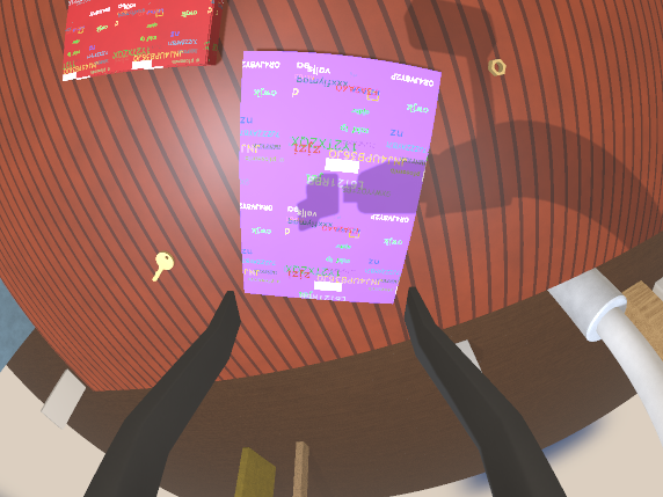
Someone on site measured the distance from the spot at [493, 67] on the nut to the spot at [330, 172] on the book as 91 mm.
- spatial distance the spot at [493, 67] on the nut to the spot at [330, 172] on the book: 91 mm.
